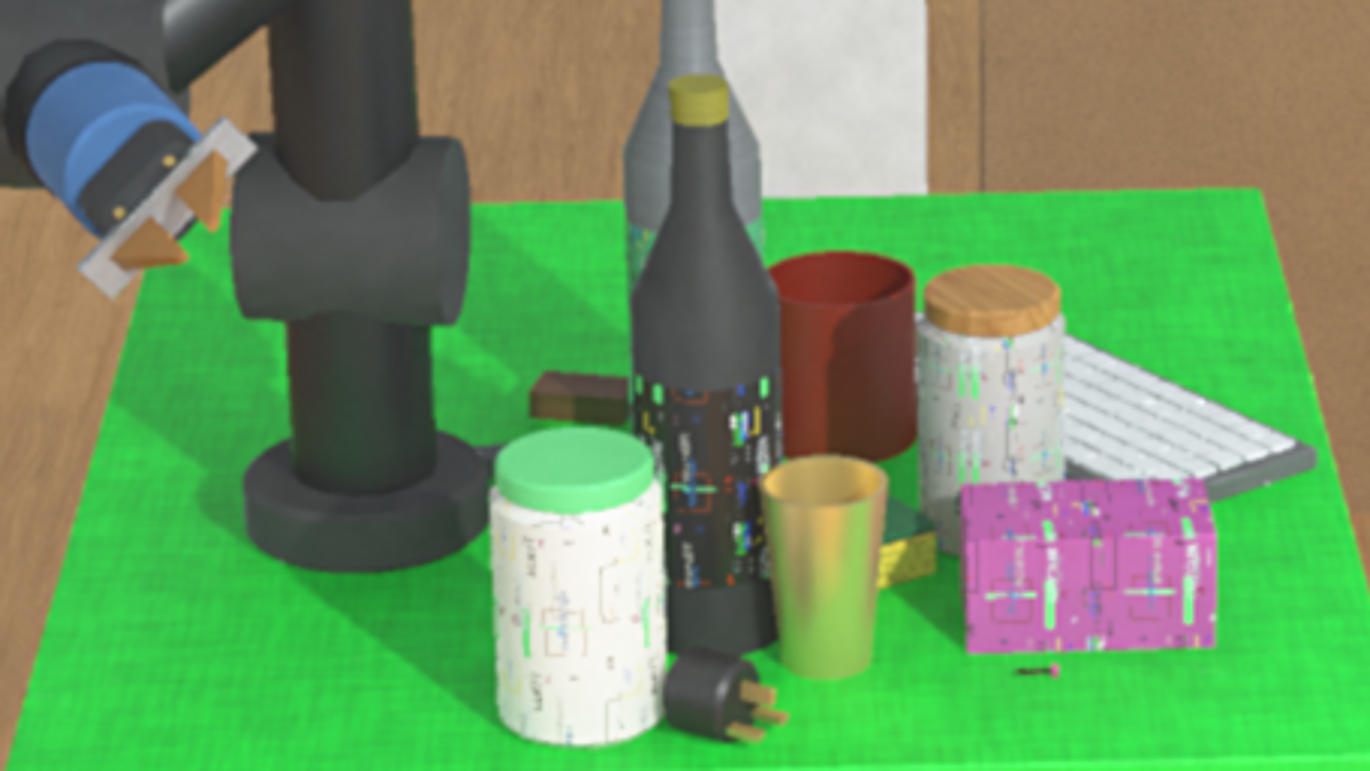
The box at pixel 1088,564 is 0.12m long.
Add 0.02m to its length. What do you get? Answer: 0.14m
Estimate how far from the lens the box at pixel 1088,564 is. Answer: approx. 2.47m
